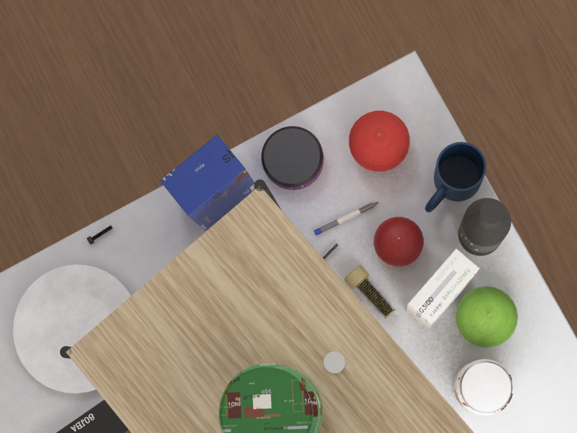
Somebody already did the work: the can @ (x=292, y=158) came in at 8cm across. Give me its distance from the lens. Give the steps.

Actual span: about 8.0 cm (as stated)
Edge pixels: (261, 158), (323, 158)
Span in pixels = 323 - 261 = 62 px
Focal length: about 1360 px
Depth = focal length * actual span / span in pixels = 1360 * 8.0 / 62 = 175.5 cm
